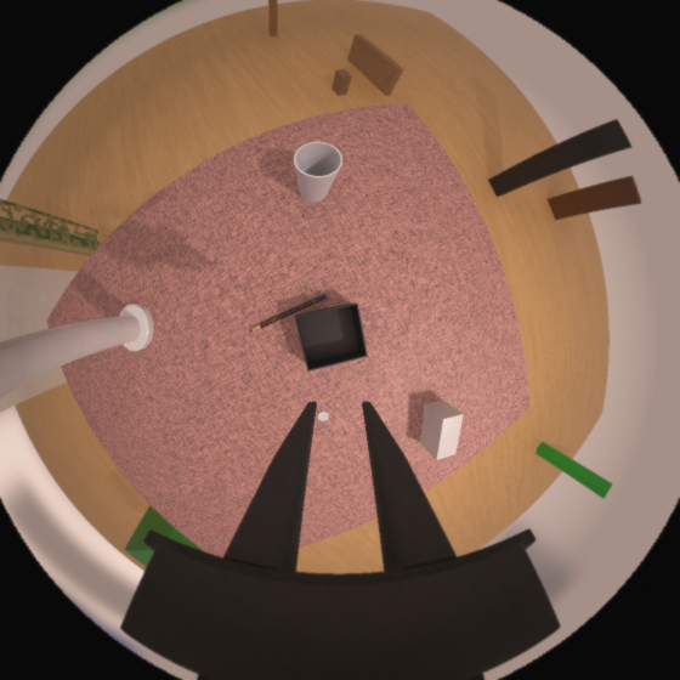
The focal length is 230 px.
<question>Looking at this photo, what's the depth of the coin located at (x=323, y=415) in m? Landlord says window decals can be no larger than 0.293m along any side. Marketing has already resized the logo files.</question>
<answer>The distance between the lens and the coin located at (x=323, y=415) is 0.417m.</answer>
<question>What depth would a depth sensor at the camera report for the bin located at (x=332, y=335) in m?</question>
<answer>The distance from the camera to the bin located at (x=332, y=335) is 0.397m.</answer>
